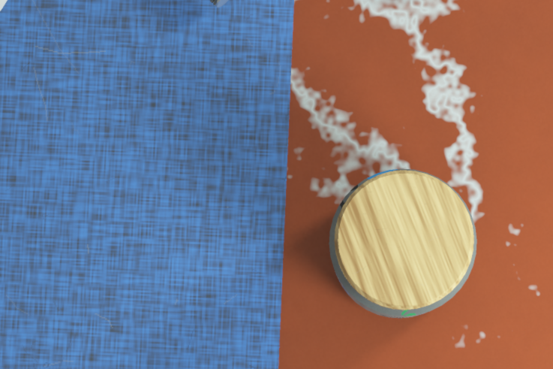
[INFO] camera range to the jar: 65.2 cm.
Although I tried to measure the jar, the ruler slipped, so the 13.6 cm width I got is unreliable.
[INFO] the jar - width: 7.9 cm.
